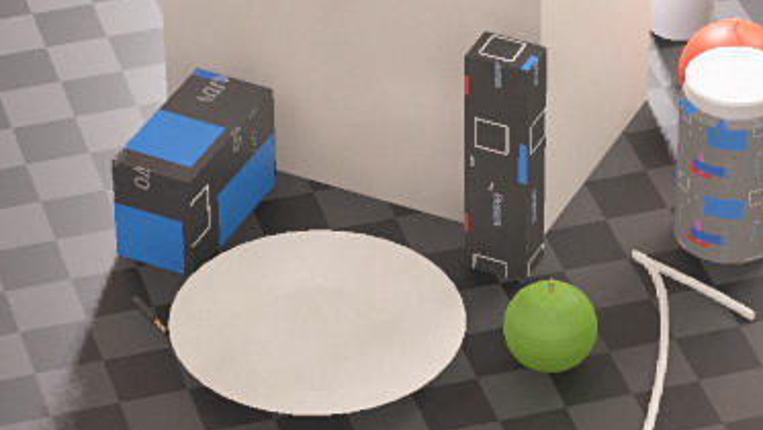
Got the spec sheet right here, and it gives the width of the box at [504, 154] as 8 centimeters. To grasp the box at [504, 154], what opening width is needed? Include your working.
Actual size = 8.0 cm (your figure)
There's nothing to calculate: the width is 8.0 cm.
